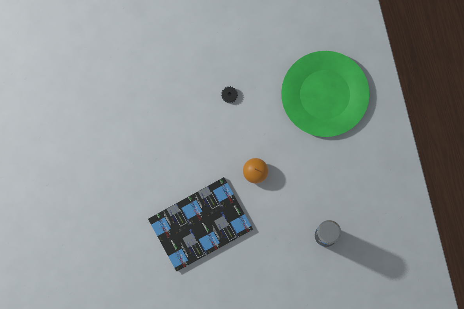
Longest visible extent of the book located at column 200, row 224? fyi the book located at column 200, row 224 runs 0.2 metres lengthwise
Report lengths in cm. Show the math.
Physical span = 20.0 cm, as given
So the length is 20.0 cm.
